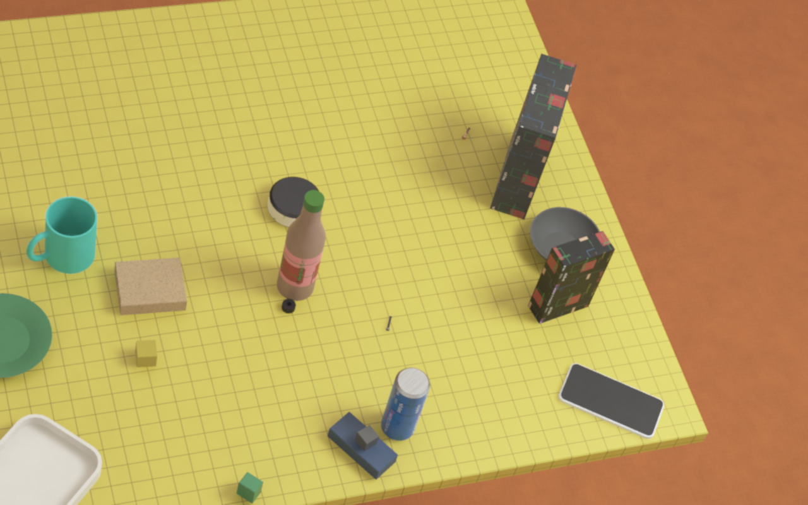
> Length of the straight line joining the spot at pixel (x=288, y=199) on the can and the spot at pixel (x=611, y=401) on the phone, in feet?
Close to 2 feet.
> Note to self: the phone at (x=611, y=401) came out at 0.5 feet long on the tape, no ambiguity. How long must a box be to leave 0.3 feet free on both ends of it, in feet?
It works out to 1.1 feet.
